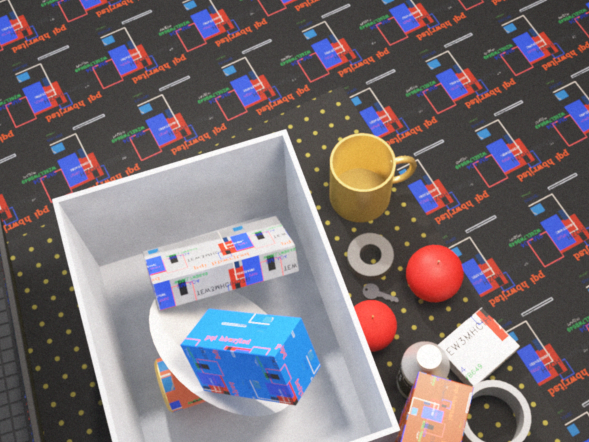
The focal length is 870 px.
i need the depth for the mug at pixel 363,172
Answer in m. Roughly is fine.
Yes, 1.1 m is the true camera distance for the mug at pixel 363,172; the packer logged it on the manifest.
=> 1.1 m
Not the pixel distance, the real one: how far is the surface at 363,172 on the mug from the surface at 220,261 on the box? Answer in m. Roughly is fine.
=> 0.28 m
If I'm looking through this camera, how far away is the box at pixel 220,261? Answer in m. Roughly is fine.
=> 0.9 m
